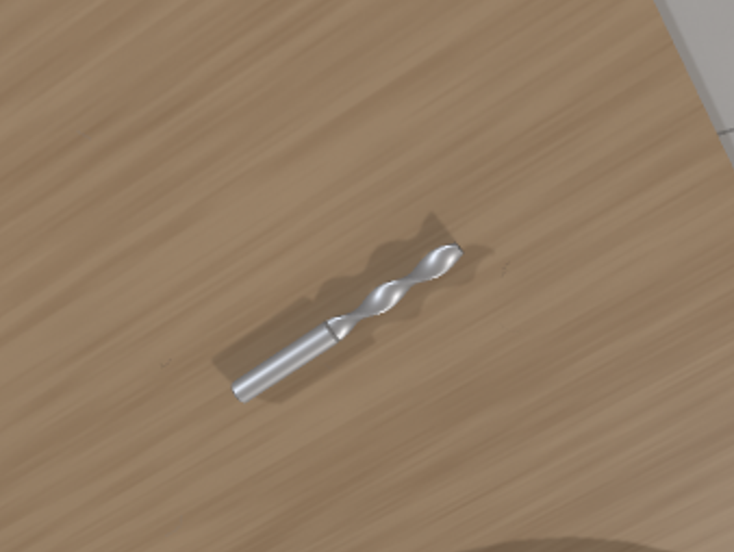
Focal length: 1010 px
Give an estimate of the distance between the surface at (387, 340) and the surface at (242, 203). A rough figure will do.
About 4 cm.
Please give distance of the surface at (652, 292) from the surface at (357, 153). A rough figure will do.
About 7 cm.
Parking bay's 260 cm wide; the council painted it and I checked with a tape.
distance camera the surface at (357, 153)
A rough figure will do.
About 21 cm.
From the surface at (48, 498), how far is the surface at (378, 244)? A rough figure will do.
About 10 cm.
